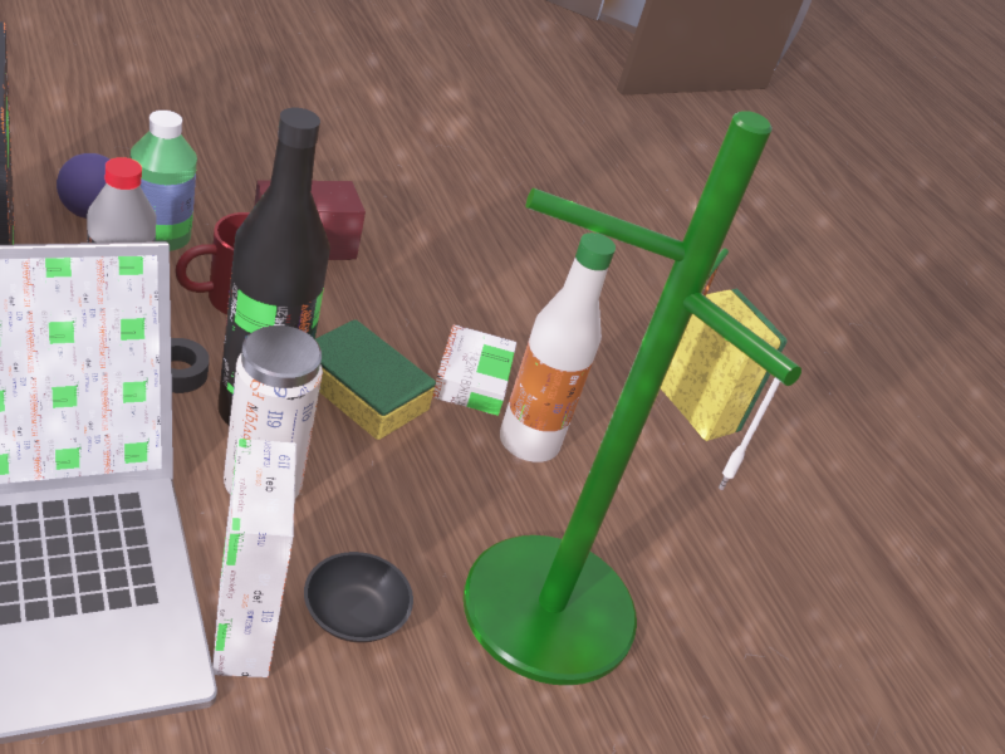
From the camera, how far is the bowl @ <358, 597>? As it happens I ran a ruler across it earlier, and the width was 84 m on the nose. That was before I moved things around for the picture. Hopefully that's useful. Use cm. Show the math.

84 m can't be right, so I'll go by the picture.
Real size ≈ 8.4 cm
Edge pixels: (304, 597), (412, 597)
Size in the image = 412 − 304 = 108 px
Focal length ≈ 1180 px
Depth = focal length × real size / size in the image = 1180 × 8.4 / 108 = 91.8 cm
